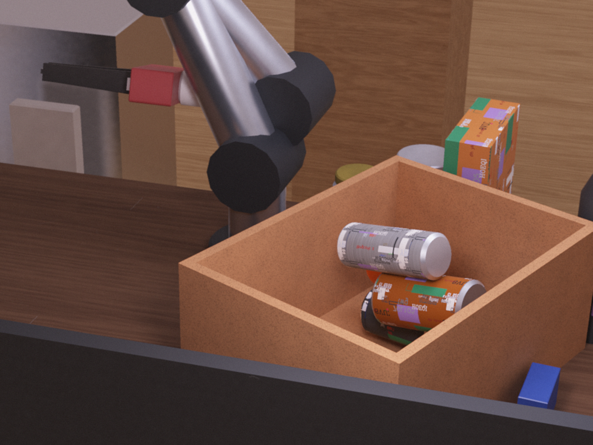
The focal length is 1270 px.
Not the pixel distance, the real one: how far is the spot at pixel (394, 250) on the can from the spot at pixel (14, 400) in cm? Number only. 47.6
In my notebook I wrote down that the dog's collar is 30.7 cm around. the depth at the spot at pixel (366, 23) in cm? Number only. 345.4
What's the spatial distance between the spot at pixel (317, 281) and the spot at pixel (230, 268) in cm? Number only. 17.9
